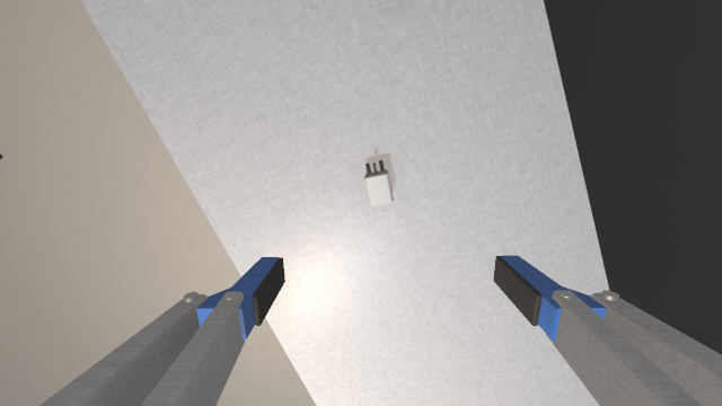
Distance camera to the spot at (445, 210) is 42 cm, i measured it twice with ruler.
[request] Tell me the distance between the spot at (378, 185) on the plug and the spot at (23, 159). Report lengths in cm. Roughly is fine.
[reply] 196
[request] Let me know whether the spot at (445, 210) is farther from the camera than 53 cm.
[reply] Nope.
